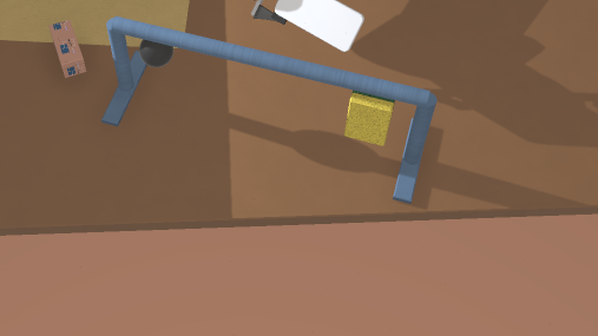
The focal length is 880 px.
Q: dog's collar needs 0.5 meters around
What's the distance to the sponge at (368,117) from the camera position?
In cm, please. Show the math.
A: True span ≈ 6.3 cm
Endpoints: (348, 113), (388, 122)
Span in pixels = √((388 - 348)² + (122 - 113)²) = 41 px
Depth = focal length × true span / span in pixels = 880 × 6.3 / 41 = 135.2 cm
